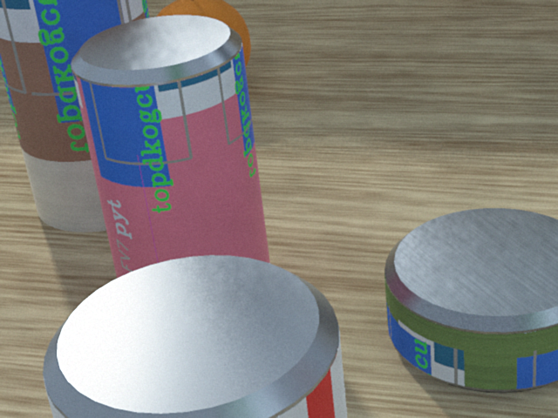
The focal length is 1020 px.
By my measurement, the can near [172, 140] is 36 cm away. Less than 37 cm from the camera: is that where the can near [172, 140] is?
yes
